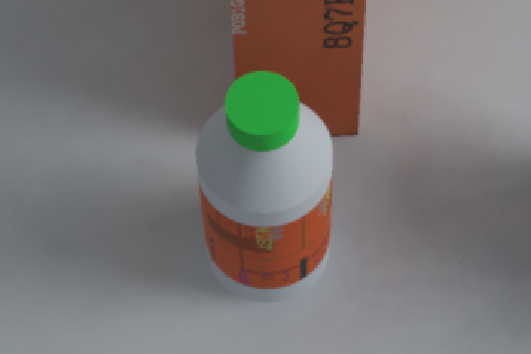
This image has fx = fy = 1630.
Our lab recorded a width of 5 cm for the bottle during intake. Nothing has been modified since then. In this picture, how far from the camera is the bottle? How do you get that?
True size ≈ 5.0 cm, as given
Opposite edges: (200, 187), (330, 187)
Size in pixels = 330 − 200 = 130 px
Distance = focal length × true size / size in pixels = 1630 × 5.0 / 130 = 62.7 cm
